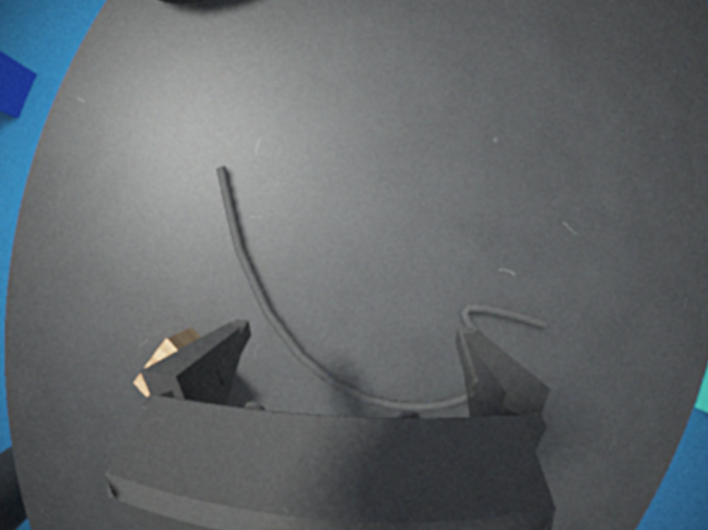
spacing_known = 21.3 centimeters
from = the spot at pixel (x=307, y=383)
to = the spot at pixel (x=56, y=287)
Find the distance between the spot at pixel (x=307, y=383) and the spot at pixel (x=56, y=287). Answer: 21.3 centimeters.
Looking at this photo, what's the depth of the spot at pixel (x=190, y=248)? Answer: 22 centimeters.
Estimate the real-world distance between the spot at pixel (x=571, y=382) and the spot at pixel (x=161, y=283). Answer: 31.2 centimeters.
